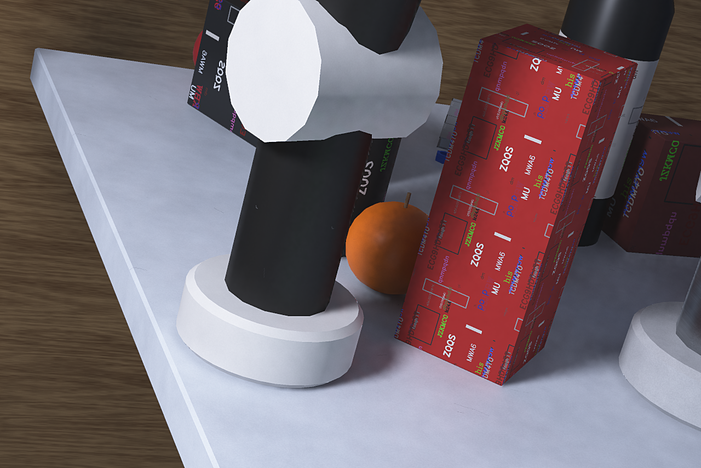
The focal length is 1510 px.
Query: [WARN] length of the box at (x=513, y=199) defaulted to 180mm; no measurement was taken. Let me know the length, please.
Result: About 205mm
